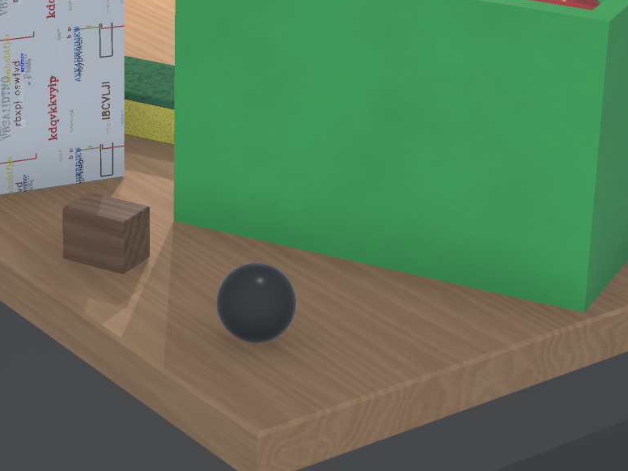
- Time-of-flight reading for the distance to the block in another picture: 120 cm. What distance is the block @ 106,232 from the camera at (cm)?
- roughly 121.6 cm
